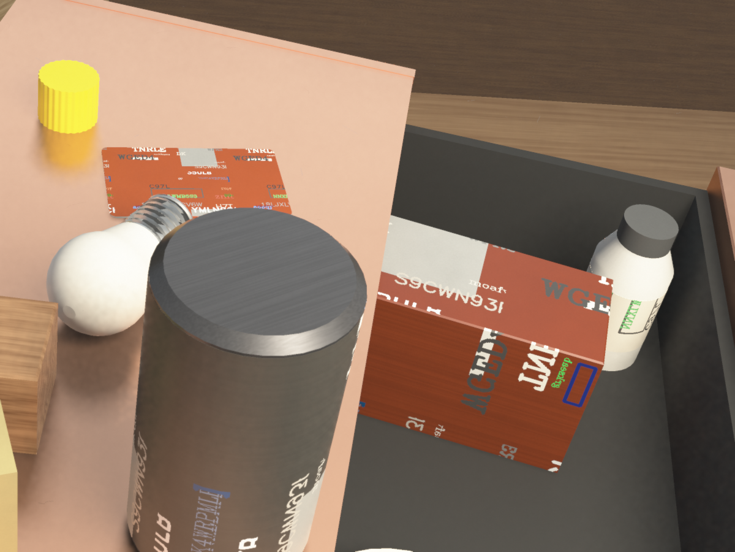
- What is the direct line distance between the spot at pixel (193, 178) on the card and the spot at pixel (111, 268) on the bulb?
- Estimated: 5 inches.
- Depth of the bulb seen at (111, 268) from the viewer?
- Maybe 19 inches.
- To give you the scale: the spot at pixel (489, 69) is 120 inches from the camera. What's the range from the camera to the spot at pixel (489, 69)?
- Depth: 120 inches.
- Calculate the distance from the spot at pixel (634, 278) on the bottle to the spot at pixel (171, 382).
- Straight line: 15 inches.
